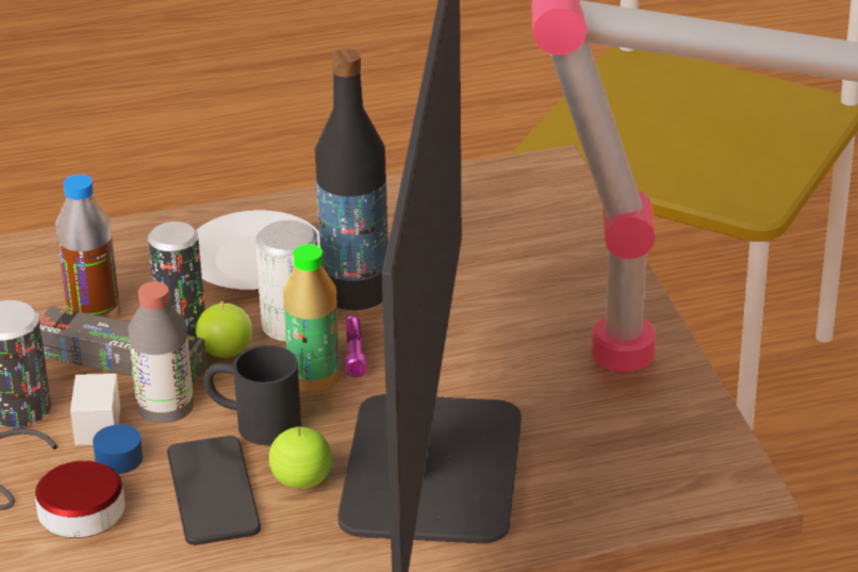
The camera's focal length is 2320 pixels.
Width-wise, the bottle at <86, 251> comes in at 0.06 m.
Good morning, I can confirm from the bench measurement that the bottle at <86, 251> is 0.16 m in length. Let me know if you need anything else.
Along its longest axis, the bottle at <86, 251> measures 0.16 m.
